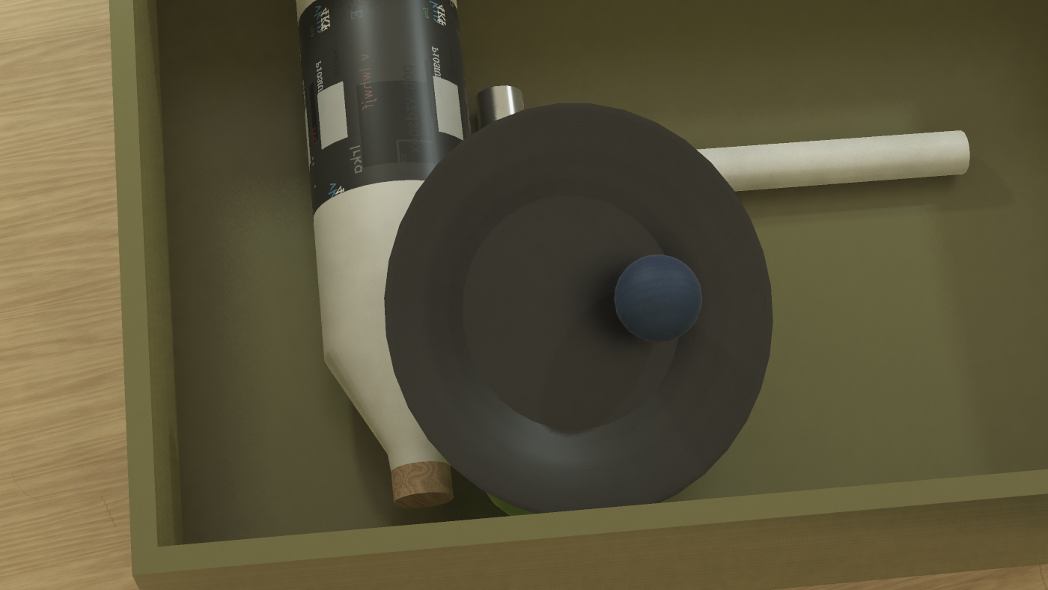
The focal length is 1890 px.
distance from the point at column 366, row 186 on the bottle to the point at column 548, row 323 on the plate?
12 centimetres.
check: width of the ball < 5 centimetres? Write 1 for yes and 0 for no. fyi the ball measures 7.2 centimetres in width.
0
